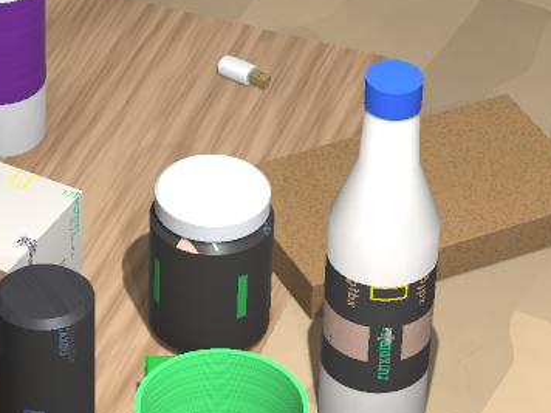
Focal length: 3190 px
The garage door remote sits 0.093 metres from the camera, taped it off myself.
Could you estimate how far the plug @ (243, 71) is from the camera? 2.02 metres or so.
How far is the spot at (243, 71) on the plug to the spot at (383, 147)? Looks like 0.37 metres.
